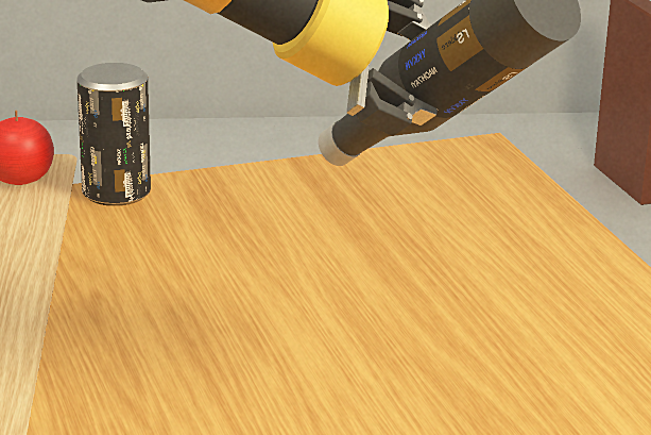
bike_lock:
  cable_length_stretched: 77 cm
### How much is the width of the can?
6.4 cm

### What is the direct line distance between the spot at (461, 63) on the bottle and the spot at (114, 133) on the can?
52 cm

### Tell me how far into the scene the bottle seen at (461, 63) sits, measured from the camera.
113.1 cm

